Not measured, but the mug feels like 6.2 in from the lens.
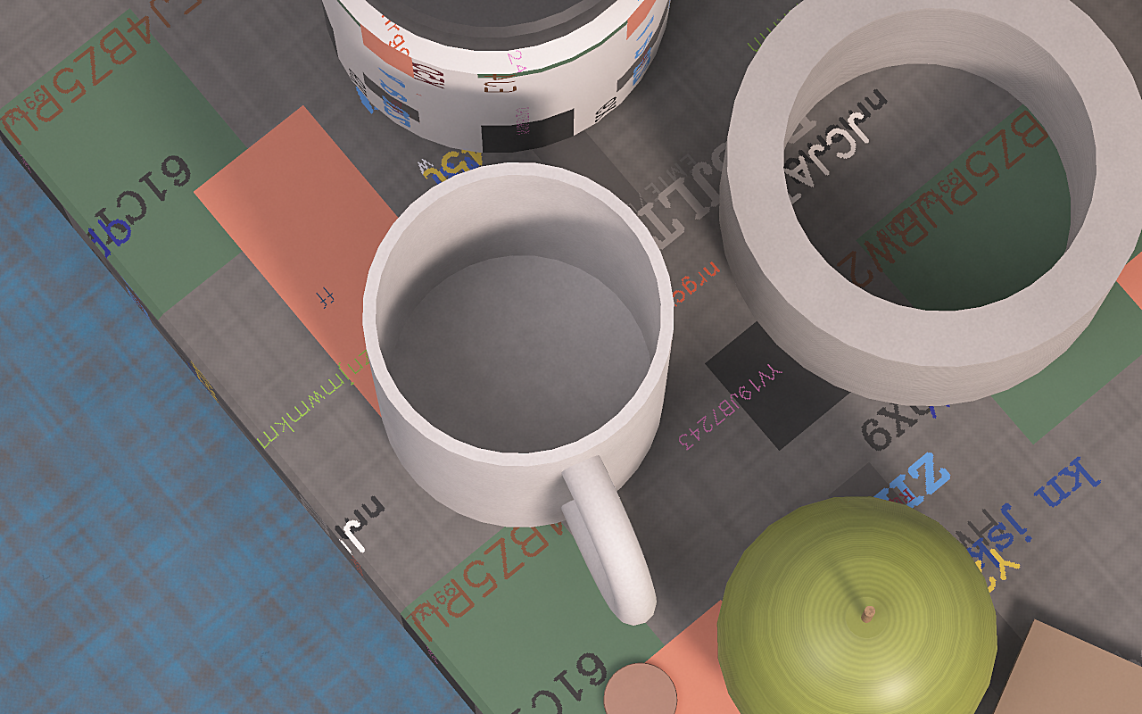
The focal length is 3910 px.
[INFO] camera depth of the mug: 38.7 in
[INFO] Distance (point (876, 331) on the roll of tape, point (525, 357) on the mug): 3.8 in
